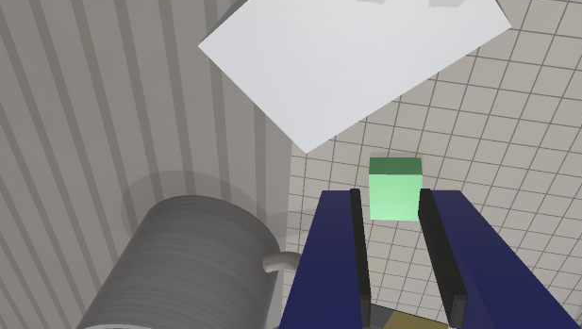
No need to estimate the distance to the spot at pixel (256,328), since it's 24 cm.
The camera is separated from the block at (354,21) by 14.5 cm.
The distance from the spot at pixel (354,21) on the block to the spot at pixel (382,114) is 7.4 cm.
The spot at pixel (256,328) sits 24 cm from the camera.
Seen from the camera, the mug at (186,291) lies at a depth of 22 cm.
